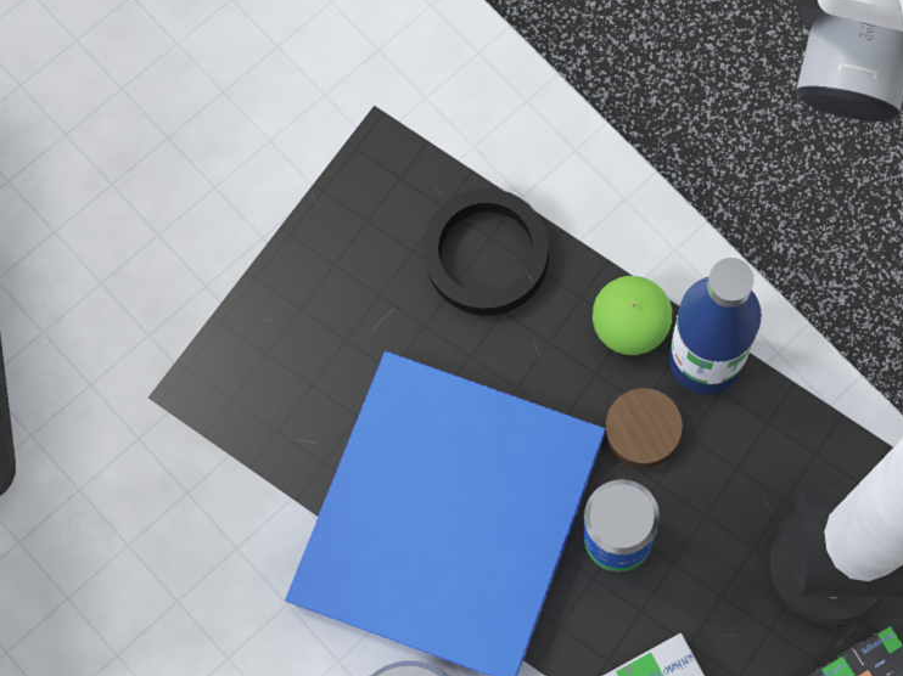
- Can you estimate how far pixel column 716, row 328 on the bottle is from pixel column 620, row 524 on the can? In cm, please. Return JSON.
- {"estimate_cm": 15.3}
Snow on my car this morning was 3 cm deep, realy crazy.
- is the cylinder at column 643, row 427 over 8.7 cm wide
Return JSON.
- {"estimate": false}
